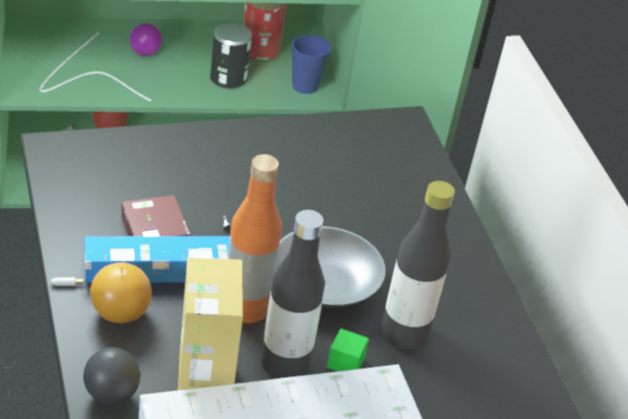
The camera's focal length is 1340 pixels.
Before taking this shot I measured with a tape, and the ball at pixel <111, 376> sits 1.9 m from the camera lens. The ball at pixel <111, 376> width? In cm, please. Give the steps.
Depth ≈ 190.0 cm, as given
Opposite edges: (83, 376), (140, 376)
Size in pixels = 140 - 83 = 57 px
Physical size = depth * size in pixels / focal length = 190.0 * 57 / 1340 = 8.1 cm
